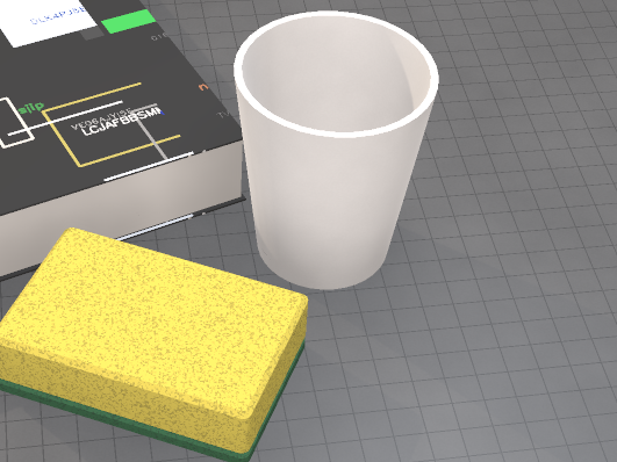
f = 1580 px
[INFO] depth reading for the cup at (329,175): 587mm.
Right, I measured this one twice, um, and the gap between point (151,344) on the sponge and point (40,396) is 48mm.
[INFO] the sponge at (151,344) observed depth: 576mm.
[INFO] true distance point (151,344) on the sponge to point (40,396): 48mm.
